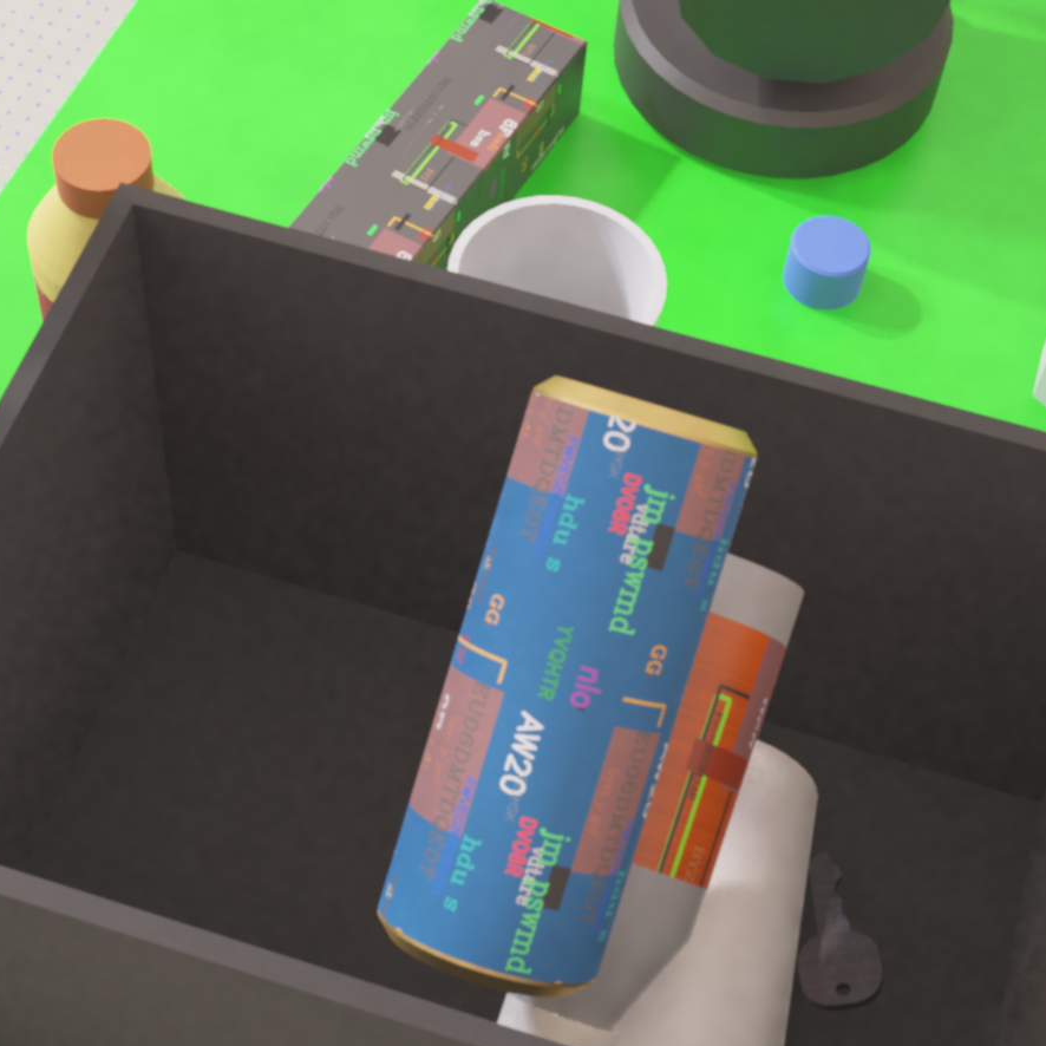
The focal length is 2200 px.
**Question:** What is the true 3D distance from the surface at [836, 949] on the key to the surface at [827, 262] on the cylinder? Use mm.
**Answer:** 278 millimetres.

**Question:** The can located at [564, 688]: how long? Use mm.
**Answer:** 133 millimetres.

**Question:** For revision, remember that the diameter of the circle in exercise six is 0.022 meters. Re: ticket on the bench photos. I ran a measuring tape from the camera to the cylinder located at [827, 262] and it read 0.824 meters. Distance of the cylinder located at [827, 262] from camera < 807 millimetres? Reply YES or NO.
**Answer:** NO.

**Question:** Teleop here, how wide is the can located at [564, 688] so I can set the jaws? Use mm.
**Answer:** 54 millimetres.

